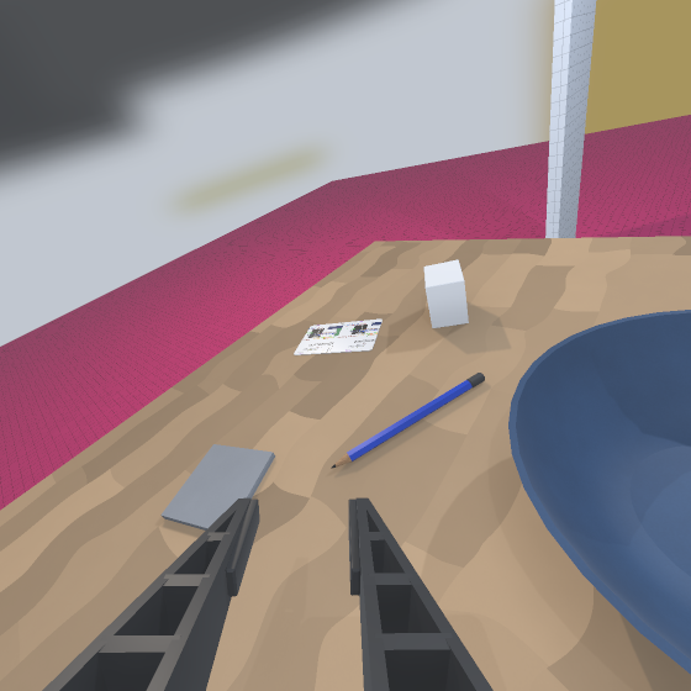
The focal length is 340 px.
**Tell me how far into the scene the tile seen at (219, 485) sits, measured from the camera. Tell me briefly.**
Close to 23.3 cm.

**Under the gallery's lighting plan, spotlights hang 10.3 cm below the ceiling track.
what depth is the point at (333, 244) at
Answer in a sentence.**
That's 286.8 cm.

